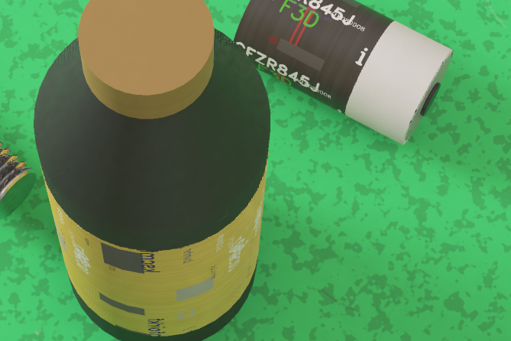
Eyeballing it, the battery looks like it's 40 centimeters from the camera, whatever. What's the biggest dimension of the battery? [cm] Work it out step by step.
Distance from the camera ≈ 49.8 cm
Edge pixels: (248, 5), (433, 100)
Apparent size = √((433 - 248)² + (100 - 5)²) = 208 px
Focal length ≈ 1630 px
Actual size = distance from the camera · apparent size / focal length = 49.8 · 208 / 1630 = 6.4 cm
